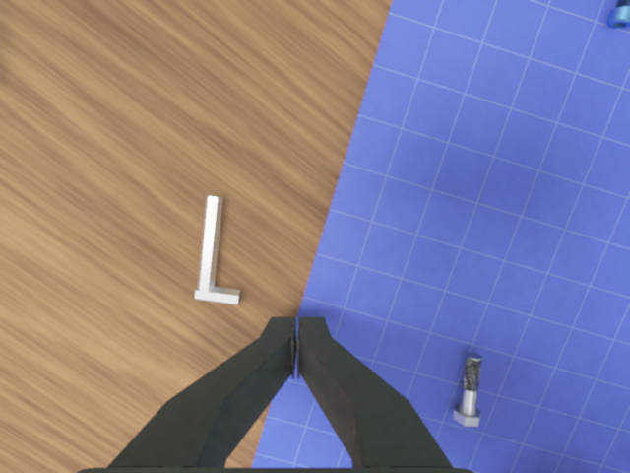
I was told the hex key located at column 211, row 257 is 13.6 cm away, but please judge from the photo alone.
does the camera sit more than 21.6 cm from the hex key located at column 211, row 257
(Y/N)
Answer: N.
